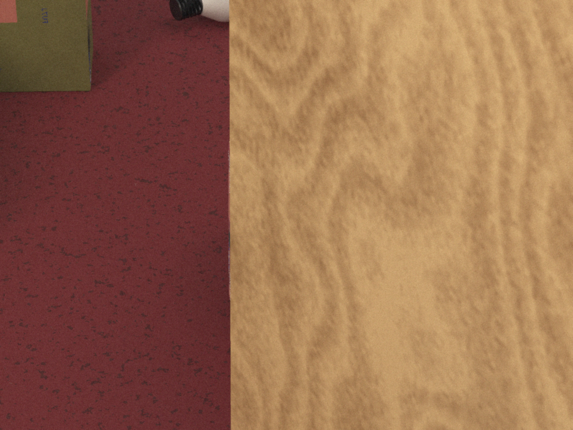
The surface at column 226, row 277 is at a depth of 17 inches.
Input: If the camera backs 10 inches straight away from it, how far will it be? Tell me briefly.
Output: That comes to 27 inches.
